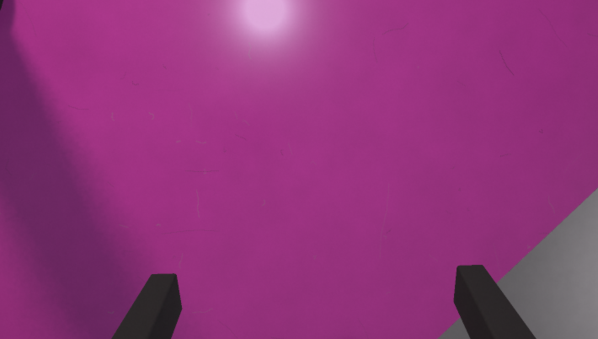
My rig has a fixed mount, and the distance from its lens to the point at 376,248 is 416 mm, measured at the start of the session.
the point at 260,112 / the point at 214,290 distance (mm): 157
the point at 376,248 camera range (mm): 416
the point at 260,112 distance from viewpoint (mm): 383
